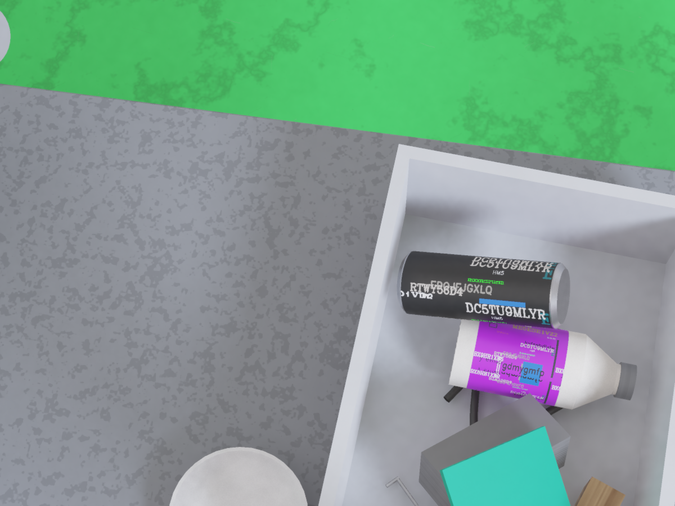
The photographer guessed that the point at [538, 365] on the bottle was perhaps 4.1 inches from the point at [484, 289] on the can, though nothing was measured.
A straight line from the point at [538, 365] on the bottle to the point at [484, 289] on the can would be 3.2 inches long.
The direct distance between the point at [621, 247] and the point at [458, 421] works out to 8.4 inches.
